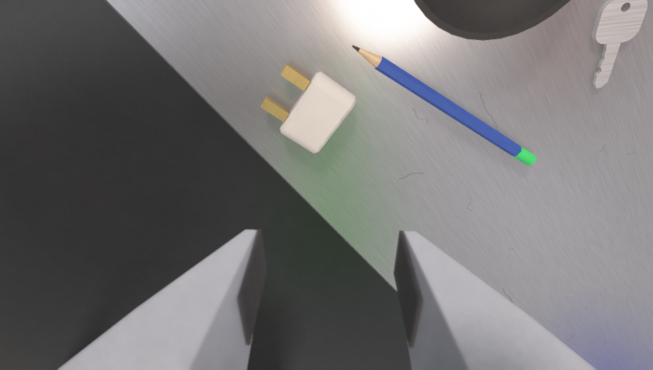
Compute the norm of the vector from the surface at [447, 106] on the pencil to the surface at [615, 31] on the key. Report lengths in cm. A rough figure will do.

9 cm.

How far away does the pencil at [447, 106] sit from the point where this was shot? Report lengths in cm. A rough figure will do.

19 cm.

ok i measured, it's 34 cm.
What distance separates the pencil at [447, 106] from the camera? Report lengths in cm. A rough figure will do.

34 cm.

